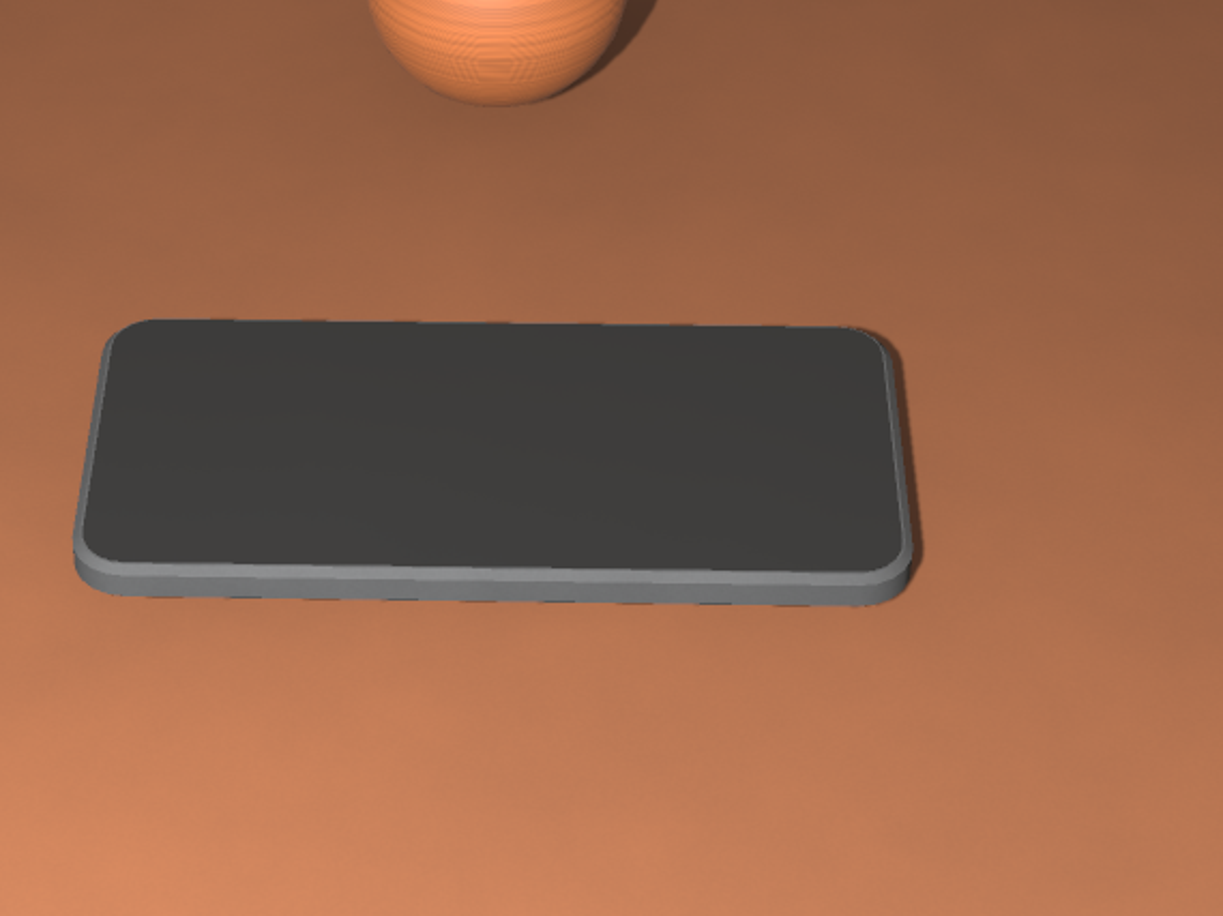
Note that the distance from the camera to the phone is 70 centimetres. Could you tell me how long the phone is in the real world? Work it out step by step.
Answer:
Distance from the camera ≈ 70.0 cm (as stated)
Edges: (87, 456), (903, 467)
Apparent span = sqrt((903 - 87)^2 + (467 - 456)^2) = 816 px
Focal length ≈ 3700 px
Real span = distance from the camera * apparent span / focal length = 70.0 * 816 / 3700 = 15.4 cm
